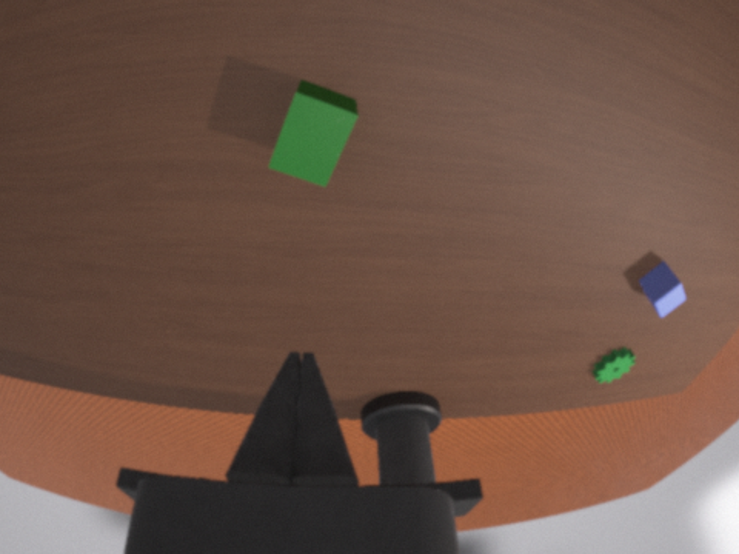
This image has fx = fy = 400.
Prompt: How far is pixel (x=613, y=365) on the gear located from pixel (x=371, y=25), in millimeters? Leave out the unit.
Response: 417

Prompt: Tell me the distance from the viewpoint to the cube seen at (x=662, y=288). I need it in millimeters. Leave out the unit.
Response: 291

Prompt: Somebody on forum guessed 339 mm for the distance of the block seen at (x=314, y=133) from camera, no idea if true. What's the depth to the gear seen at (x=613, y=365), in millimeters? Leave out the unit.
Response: 388

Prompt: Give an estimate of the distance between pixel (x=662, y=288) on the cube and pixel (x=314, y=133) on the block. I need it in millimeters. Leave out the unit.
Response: 320

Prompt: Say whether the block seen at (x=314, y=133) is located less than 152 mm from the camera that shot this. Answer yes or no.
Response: No

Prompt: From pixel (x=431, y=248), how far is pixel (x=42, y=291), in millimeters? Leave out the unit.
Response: 350

